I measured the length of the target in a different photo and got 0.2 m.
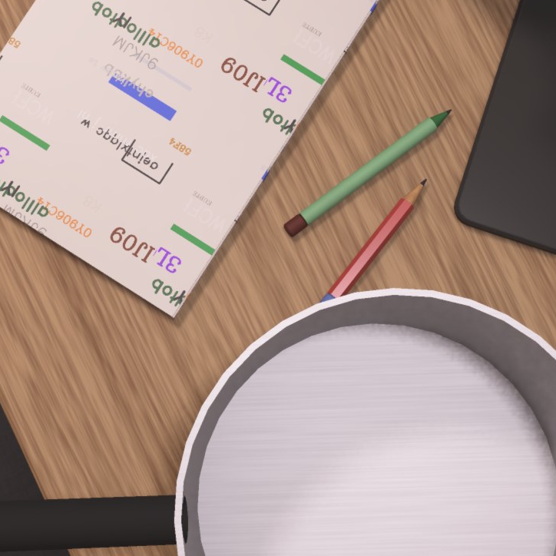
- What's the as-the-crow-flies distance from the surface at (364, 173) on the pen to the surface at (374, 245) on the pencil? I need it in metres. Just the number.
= 0.038
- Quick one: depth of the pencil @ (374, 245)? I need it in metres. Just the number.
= 0.727
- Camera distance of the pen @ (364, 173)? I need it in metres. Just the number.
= 0.732
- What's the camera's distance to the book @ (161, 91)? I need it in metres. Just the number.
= 0.733
